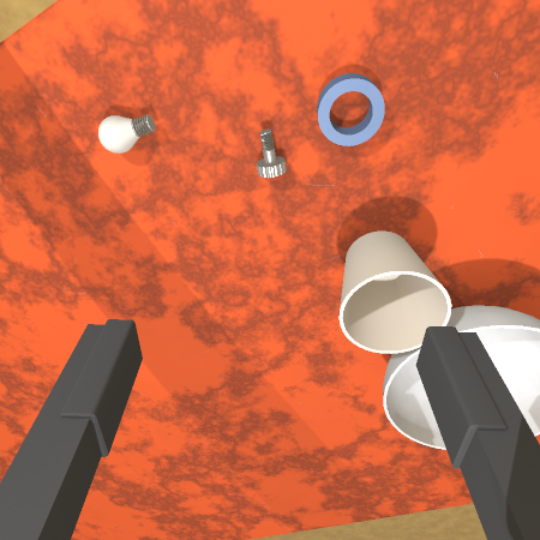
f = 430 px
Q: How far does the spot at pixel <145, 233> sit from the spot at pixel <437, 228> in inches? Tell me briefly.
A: About 10.8 inches apart.
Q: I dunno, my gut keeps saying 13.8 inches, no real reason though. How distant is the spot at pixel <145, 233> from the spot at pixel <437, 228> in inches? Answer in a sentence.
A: It comes to 10.8 inches.
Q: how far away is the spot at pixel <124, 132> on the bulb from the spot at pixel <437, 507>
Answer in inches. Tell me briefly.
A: Around 27.5 inches, point to point.
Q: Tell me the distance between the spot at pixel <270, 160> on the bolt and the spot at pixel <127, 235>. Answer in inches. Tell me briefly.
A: Close to 6.5 inches.
